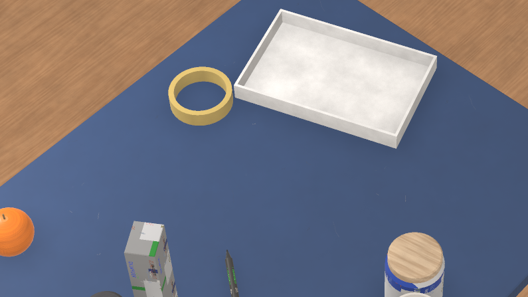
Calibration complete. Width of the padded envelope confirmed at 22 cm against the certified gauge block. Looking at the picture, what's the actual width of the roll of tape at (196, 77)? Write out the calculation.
Distance ~ 211.7 cm
Edge pixels: (169, 101), (231, 91)
Size in pixels = sqrt((231 - 169)**2 + (101 - 91)**2) = 63 px
Focal length ~ 1460 px
Actual size = distance * size in pixels / focal length = 211.7 * 63 / 1460 = 9.1 cm
